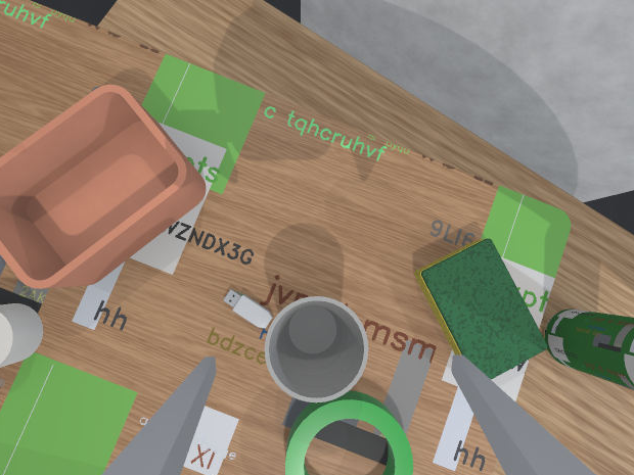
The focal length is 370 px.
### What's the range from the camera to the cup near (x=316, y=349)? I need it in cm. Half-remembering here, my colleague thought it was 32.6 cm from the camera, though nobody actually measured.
~33.3 cm

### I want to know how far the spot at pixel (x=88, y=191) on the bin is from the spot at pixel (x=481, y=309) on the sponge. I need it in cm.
~36.7 cm

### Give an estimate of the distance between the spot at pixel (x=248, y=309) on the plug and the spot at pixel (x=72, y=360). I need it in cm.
~16.3 cm

